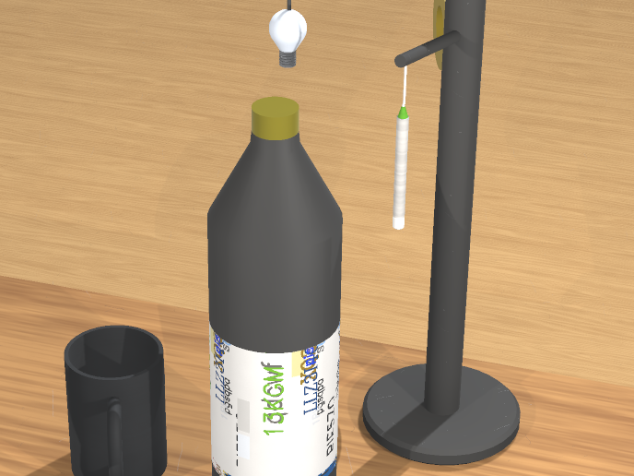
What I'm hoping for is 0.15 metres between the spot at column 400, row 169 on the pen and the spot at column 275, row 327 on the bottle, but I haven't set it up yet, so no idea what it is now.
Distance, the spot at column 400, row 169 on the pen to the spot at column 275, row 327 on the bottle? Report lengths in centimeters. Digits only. 13.1
